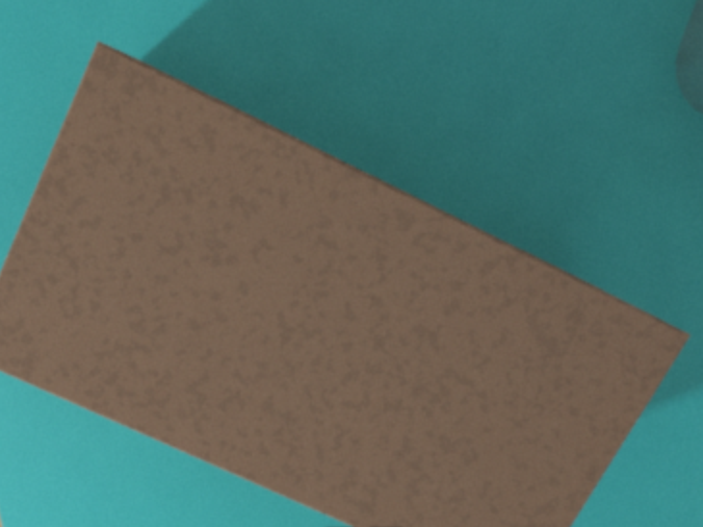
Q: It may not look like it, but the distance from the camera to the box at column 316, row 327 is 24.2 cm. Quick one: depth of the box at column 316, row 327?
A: 24.2 cm.
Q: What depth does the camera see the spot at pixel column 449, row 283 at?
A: 24.5 cm from the camera.
